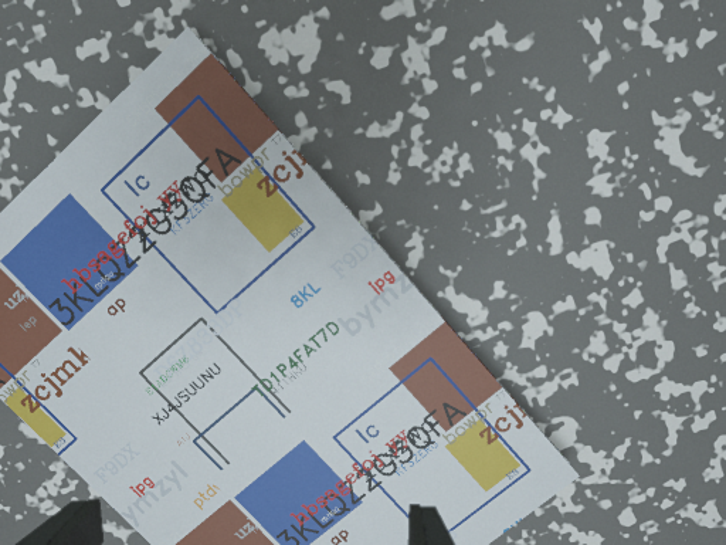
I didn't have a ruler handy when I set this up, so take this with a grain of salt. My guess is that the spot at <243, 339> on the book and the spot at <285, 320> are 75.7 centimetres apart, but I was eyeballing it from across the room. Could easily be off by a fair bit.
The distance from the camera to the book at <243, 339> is 18 centimetres.
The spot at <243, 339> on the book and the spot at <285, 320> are 1.7 centimetres apart.
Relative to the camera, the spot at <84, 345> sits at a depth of 18.1 centimetres.
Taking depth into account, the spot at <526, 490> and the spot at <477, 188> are 11.6 centimetres apart.
